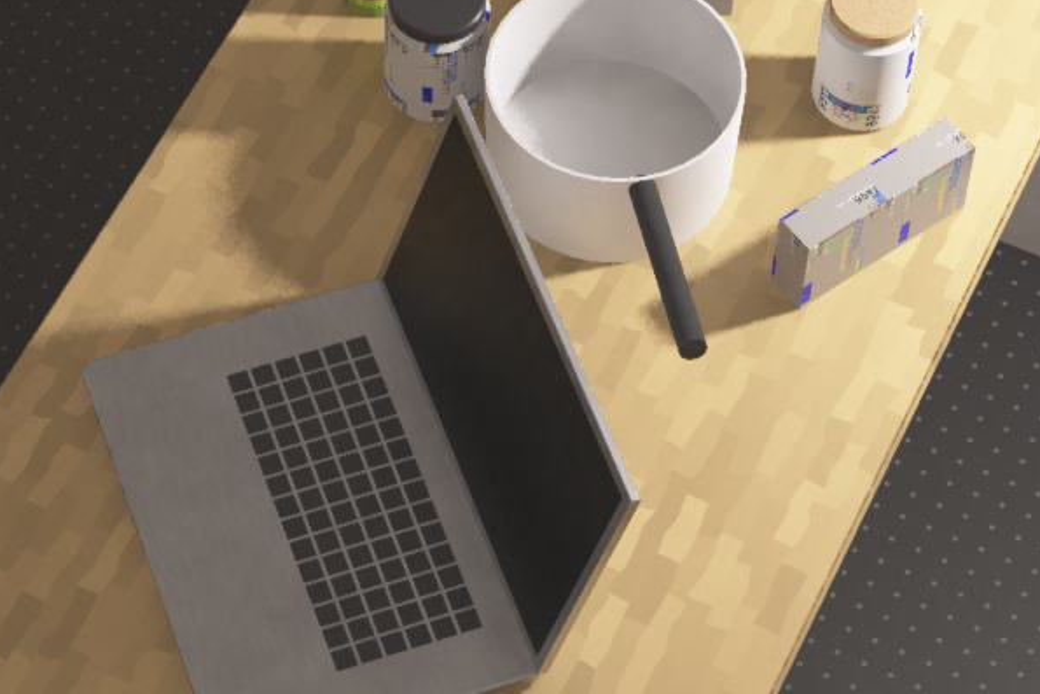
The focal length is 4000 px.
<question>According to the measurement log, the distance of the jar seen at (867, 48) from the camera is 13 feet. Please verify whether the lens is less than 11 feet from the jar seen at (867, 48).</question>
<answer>No</answer>
